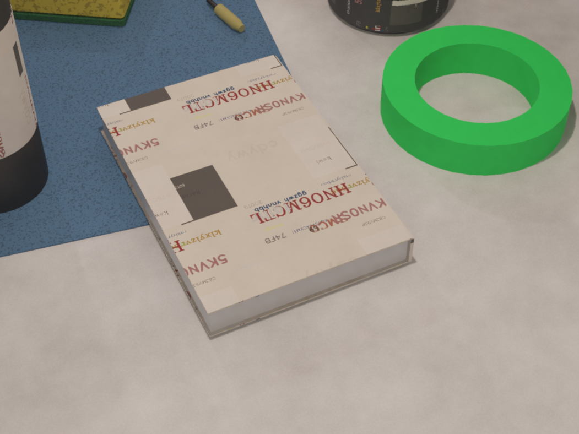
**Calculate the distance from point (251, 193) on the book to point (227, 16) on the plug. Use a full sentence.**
In the real scene, point (251, 193) on the book and point (227, 16) on the plug are separated by 0.183 meters, point to point.

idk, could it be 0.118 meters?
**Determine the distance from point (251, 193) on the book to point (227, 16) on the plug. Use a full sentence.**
Going straight from point (251, 193) on the book to point (227, 16) on the plug covers 0.183 meters.

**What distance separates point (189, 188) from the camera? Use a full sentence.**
In camera coordinates, point (189, 188) has a depth of 0.583 meters.

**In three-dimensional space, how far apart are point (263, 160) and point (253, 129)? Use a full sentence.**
The straight-line distance between point (263, 160) and point (253, 129) is 0.027 meters.

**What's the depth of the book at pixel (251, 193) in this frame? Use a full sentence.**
The book at pixel (251, 193) is at a depth of 0.581 meters.

